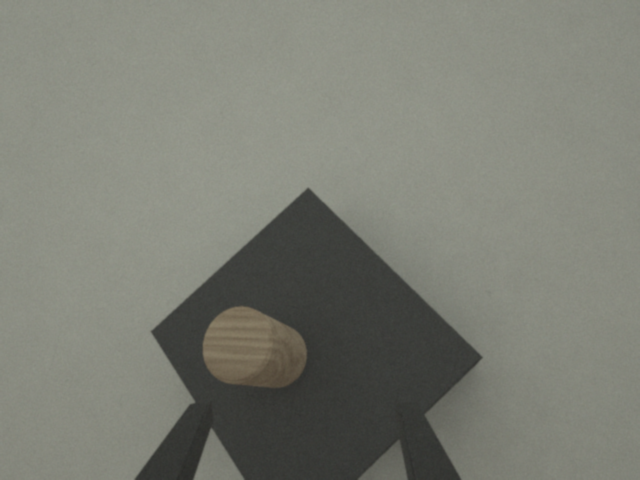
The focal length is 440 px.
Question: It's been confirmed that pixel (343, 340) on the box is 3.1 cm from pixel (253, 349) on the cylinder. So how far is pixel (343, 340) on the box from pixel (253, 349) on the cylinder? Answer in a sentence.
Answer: The Euclidean distance from pixel (343, 340) on the box to pixel (253, 349) on the cylinder measures 3.1 cm.

